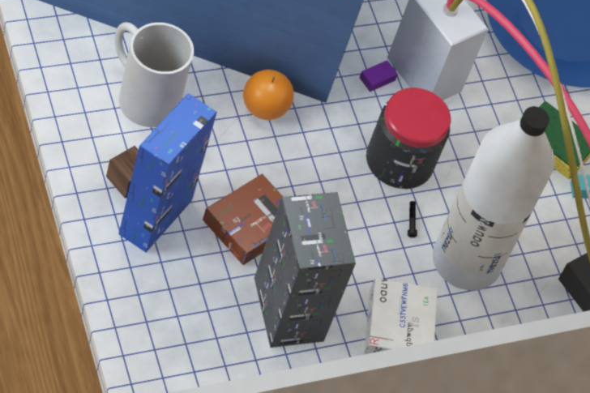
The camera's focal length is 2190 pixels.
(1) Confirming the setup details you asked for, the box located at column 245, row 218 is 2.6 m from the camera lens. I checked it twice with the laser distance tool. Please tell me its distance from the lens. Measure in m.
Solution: Using the given value, 2.6 m.
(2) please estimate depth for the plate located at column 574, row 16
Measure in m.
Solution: It's 2.9 m away.
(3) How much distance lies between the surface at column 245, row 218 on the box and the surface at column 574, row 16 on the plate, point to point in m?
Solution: Straight line: 0.6 m.
